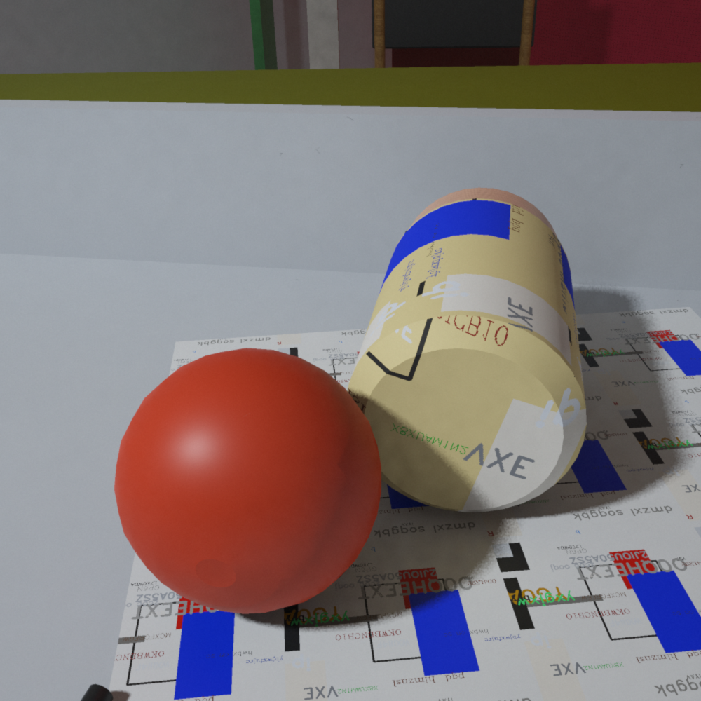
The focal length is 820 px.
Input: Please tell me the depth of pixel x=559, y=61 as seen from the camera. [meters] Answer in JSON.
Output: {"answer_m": 3.395}
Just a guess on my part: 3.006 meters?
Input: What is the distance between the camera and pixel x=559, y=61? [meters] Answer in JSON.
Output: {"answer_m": 3.395}
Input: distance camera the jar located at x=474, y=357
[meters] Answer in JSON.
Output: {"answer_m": 0.2}
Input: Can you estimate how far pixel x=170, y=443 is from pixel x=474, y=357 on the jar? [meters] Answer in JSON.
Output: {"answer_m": 0.076}
